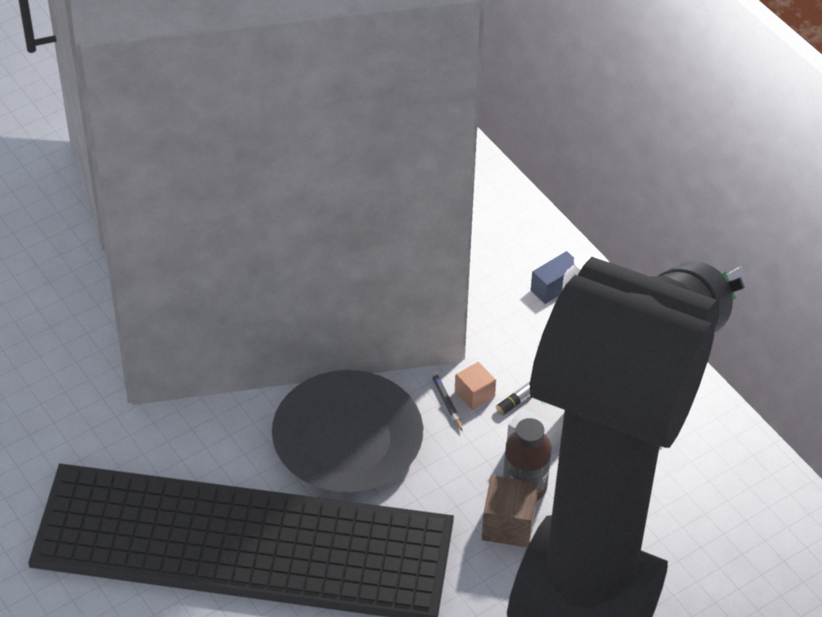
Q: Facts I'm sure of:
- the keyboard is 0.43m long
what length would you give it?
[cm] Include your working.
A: Physical span = 43.0 cm (your figure)
No estimate is needed, so the answer is 43.0 cm.
